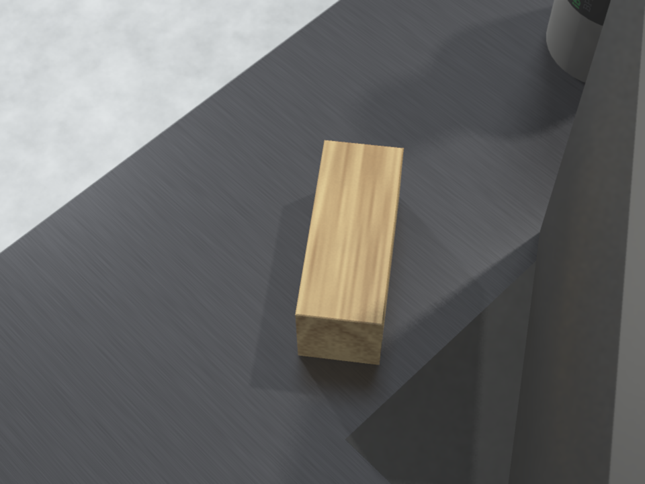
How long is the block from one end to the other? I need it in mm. Around 92 millimeters.
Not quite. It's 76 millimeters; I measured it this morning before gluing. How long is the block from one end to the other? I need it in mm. 76 millimeters.
